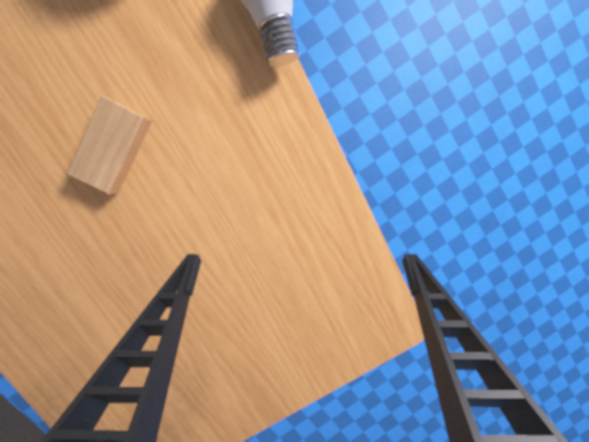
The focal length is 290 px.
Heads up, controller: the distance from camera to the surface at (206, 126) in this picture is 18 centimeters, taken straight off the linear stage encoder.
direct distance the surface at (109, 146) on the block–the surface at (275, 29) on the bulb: 11 centimeters
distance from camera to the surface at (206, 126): 18 centimeters
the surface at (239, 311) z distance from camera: 20 centimeters
